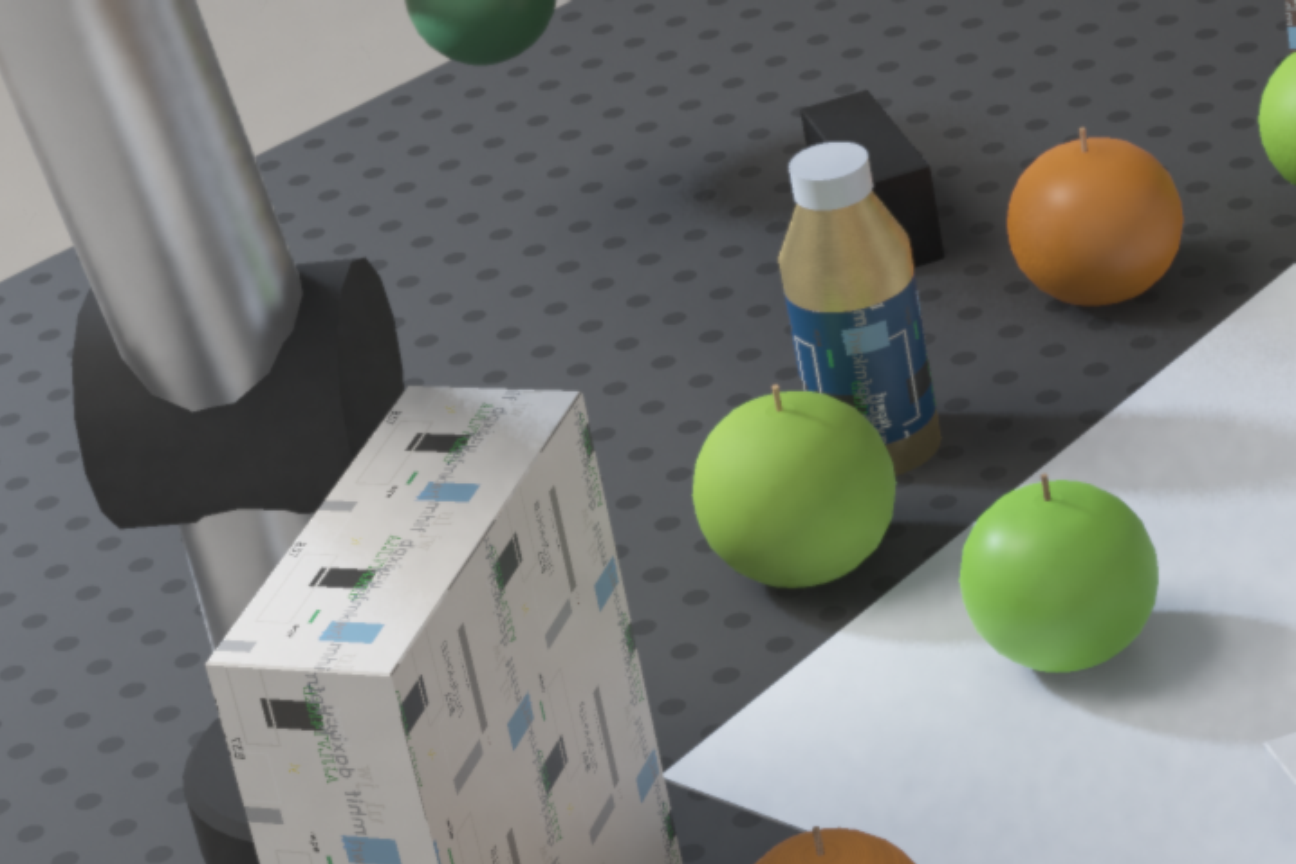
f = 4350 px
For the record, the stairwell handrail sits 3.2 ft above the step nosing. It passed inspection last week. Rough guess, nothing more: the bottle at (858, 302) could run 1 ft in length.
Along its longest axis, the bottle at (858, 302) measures 0.4 ft.
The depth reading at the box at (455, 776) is 4.3 ft.
